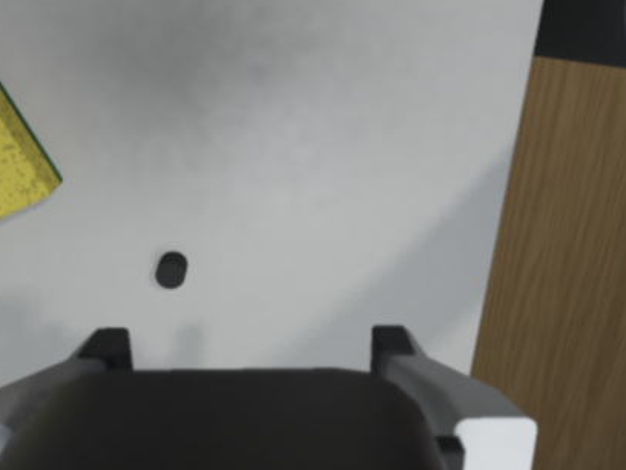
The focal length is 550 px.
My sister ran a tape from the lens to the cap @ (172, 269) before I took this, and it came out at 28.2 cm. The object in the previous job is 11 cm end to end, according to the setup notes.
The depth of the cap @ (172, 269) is 28.2 cm.
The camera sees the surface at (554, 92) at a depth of 94.8 cm.
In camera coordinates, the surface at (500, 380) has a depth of 116.2 cm.
